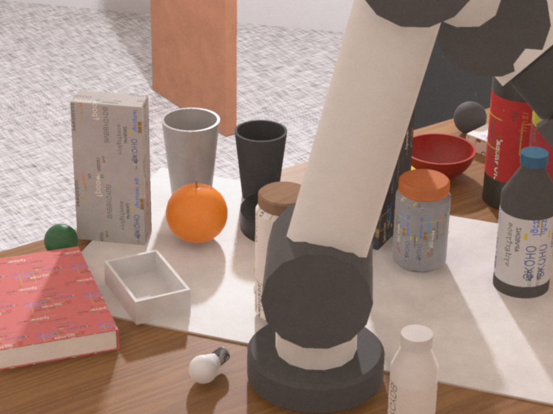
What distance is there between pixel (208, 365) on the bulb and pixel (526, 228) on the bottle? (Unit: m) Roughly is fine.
0.4
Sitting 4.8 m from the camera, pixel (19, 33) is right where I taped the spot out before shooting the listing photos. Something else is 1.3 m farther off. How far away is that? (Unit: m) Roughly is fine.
6.1
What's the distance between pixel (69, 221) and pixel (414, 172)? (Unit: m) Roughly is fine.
2.1
